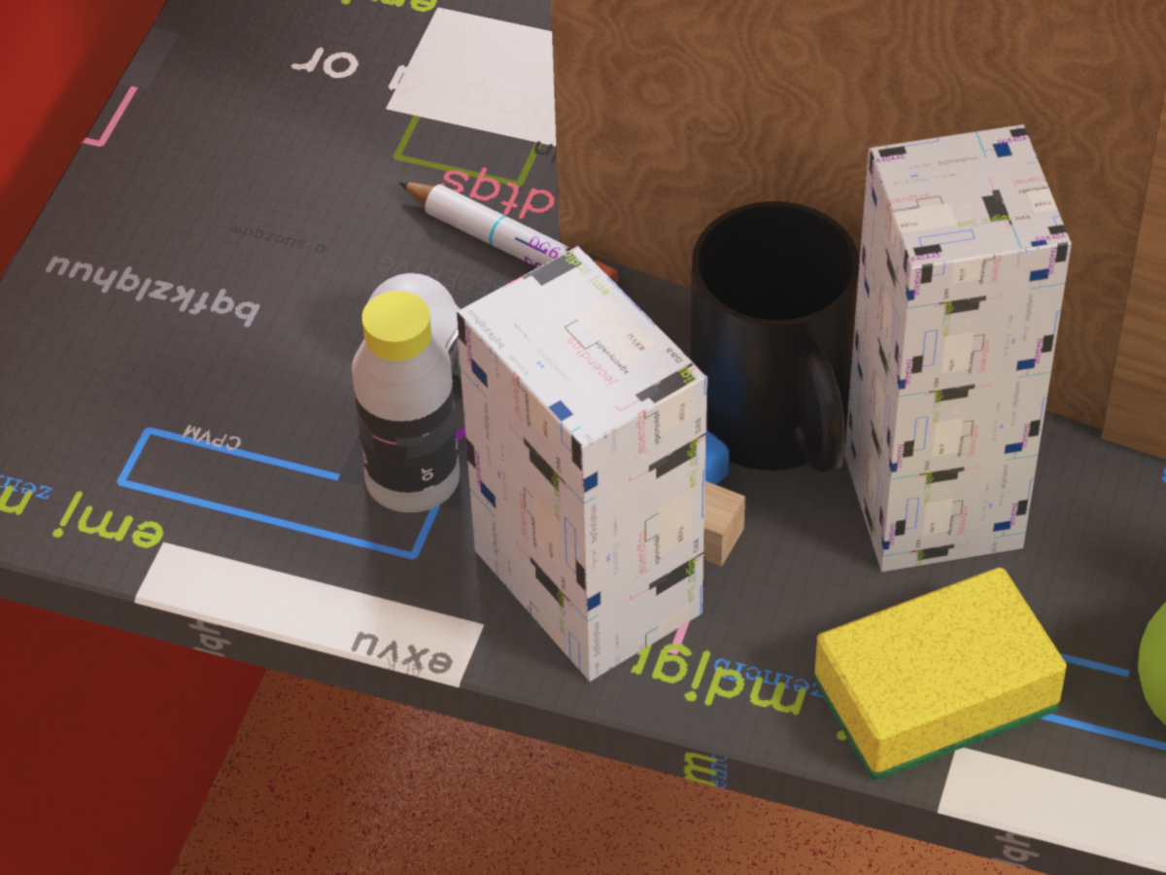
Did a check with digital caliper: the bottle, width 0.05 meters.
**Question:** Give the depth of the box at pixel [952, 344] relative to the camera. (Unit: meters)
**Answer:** 1.44

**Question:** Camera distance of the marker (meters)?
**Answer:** 1.71

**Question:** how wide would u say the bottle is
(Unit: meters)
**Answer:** 0.05

